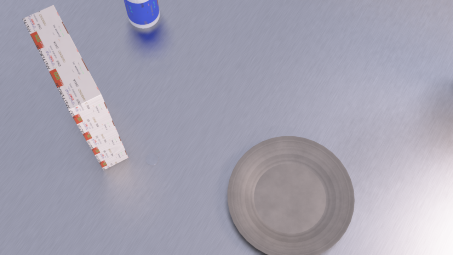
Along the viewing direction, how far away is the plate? 1168 mm
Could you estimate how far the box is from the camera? 924 mm
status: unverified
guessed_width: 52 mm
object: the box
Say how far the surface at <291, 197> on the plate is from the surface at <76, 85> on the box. 473 mm
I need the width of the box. 54 mm
